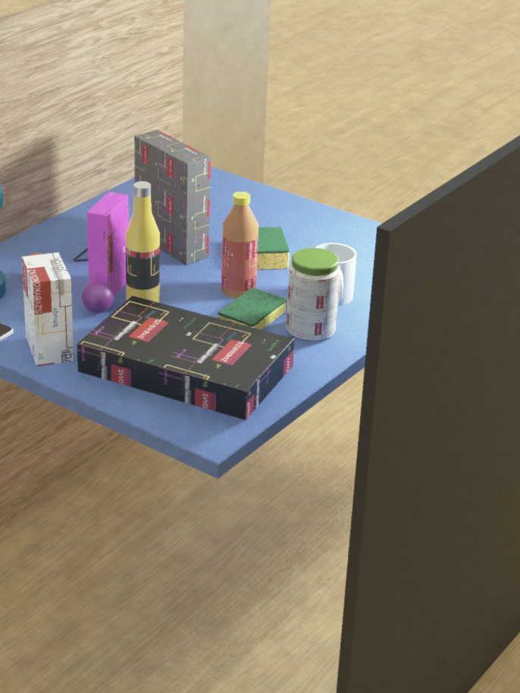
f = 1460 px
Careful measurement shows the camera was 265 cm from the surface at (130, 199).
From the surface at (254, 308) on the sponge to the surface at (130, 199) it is 49 cm.
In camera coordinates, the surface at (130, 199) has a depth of 265 cm.
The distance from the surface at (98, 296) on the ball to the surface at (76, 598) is 62 cm.
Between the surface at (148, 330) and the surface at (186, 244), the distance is 31 cm.
